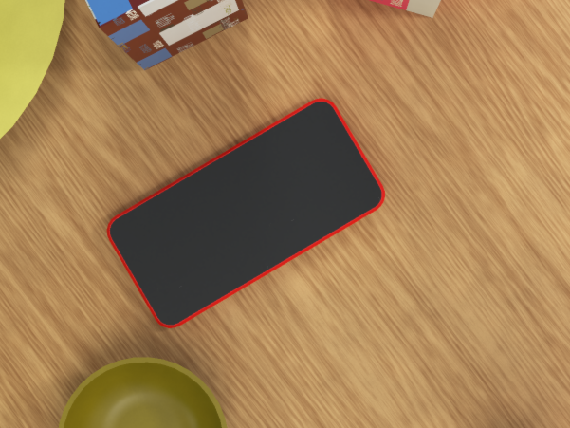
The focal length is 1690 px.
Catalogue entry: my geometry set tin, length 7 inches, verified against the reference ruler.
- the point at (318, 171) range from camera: 40 inches
